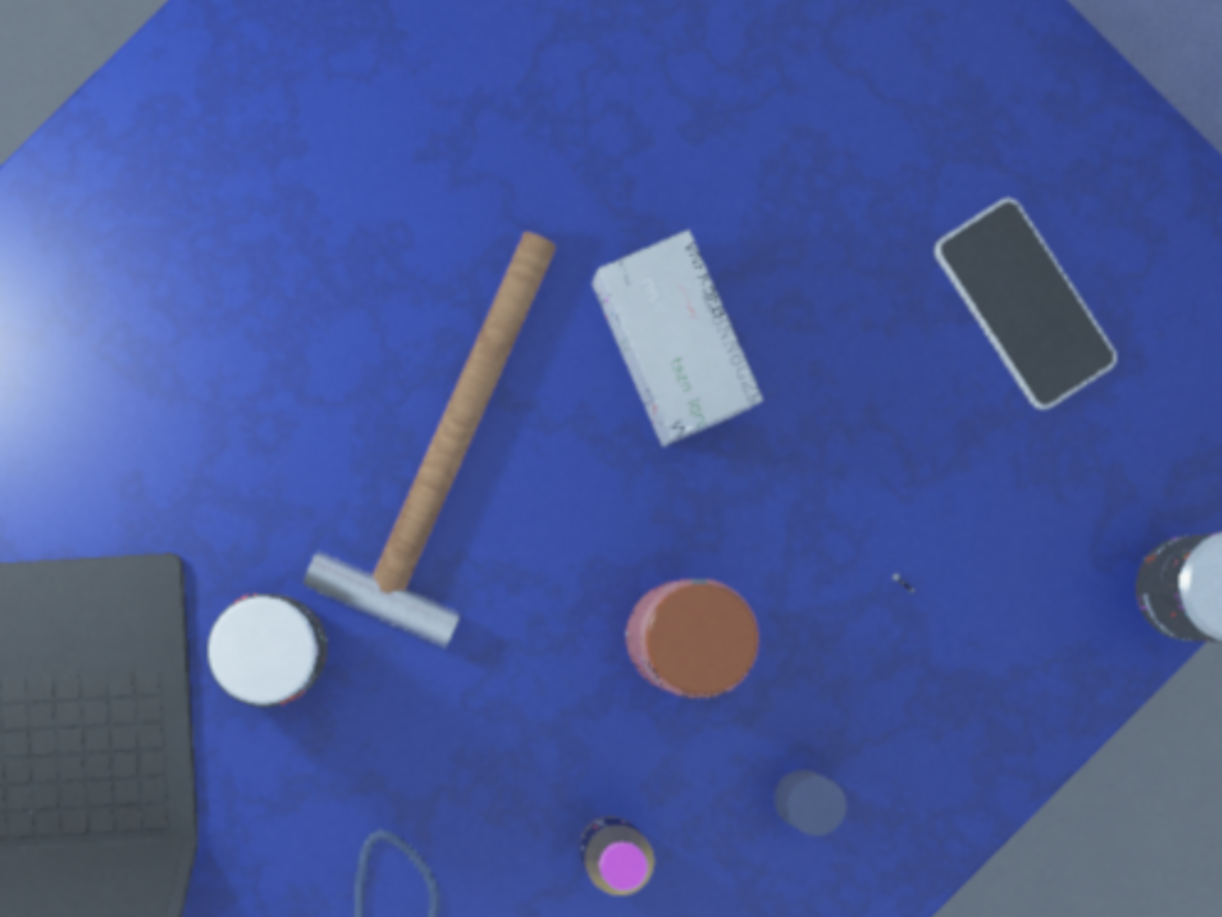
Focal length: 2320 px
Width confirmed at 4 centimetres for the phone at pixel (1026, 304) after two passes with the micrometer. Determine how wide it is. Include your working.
True size ≈ 4.0 cm (from the question)
No estimate is needed, so the answer is 4.0 cm.
